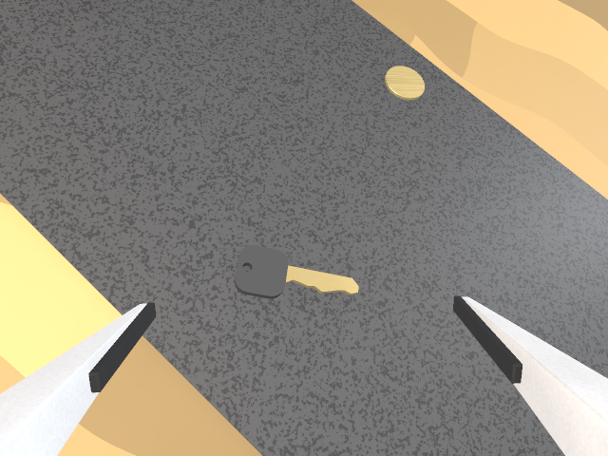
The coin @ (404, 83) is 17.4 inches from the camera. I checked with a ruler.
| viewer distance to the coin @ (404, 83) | 17.4 inches |
